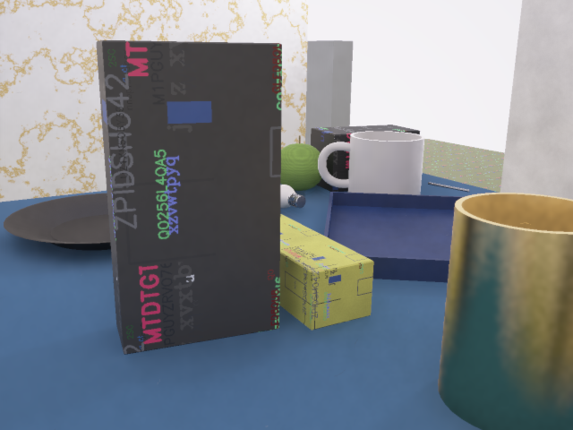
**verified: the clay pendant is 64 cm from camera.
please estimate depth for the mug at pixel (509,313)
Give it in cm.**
25 cm

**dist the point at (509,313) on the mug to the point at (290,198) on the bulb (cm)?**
39 cm

